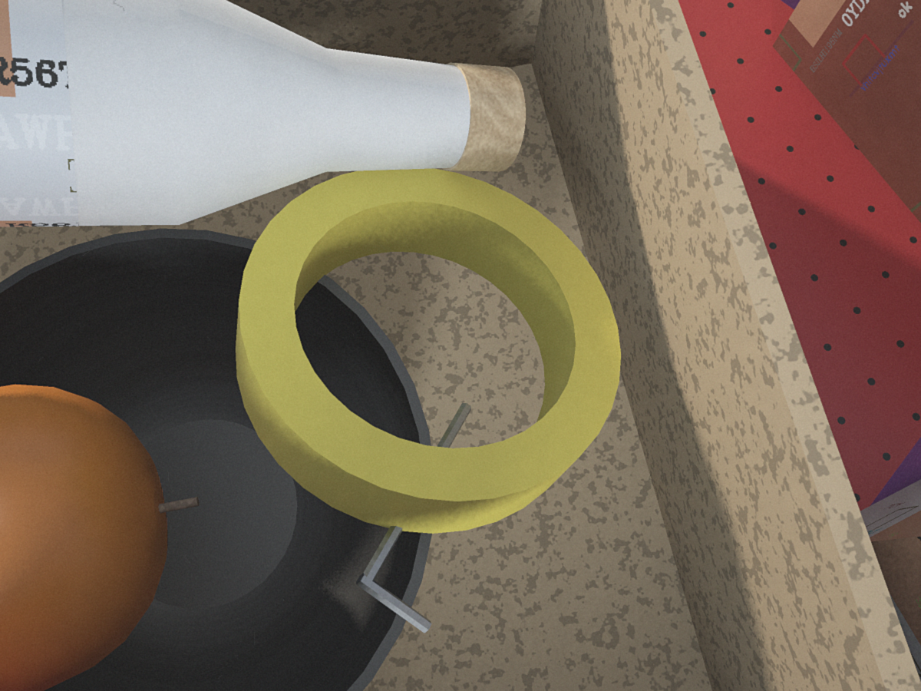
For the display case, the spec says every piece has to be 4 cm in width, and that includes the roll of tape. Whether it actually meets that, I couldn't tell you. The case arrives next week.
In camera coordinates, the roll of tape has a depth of 24 cm.
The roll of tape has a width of 10 cm.
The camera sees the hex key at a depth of 20 cm.
